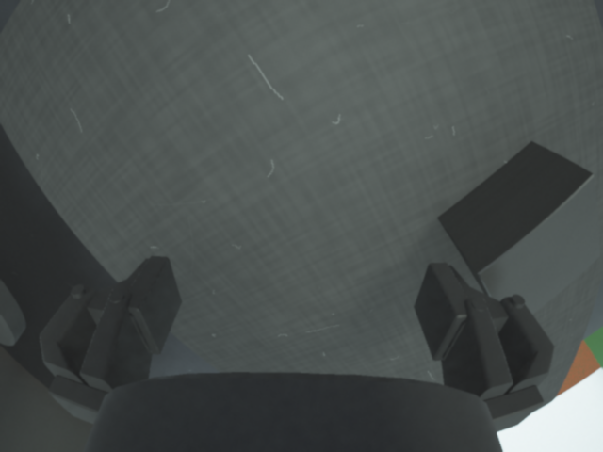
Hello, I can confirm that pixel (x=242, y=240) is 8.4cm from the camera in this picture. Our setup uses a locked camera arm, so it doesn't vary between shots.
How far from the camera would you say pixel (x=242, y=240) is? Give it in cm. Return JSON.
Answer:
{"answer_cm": 8.4}
